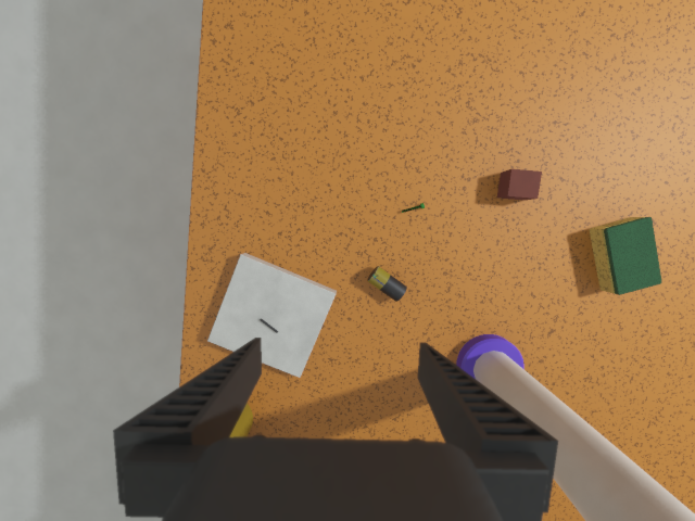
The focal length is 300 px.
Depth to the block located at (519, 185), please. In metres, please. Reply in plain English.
About 0.392 meters.
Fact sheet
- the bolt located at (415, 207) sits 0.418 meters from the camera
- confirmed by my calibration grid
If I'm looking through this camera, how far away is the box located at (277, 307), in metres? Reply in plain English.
That's 0.419 meters.
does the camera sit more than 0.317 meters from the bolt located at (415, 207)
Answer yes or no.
Yes.
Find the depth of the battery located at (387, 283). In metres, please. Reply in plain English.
The depth is 0.41 meters.
